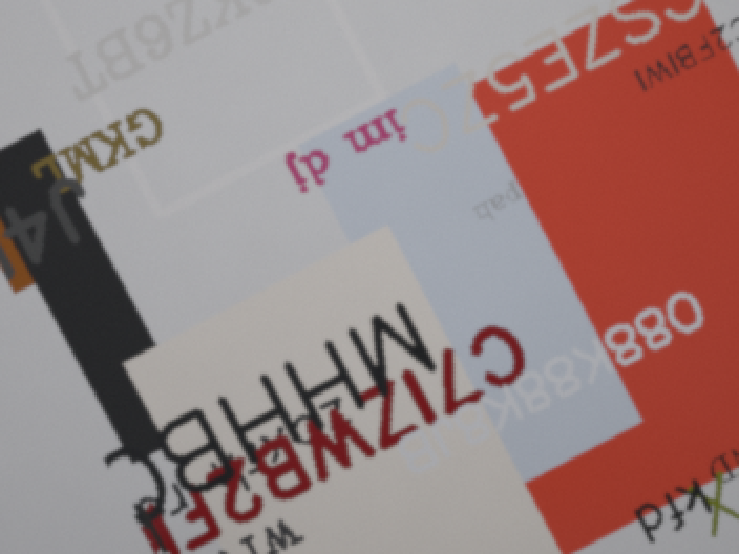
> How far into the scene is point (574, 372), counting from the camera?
I'd say 0.121m.
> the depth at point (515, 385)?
It's roughly 0.123m from the lens.
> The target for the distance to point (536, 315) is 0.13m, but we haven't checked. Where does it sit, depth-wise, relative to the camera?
It's 0.122m away.
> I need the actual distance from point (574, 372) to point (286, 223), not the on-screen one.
The distance is about 0.058m.
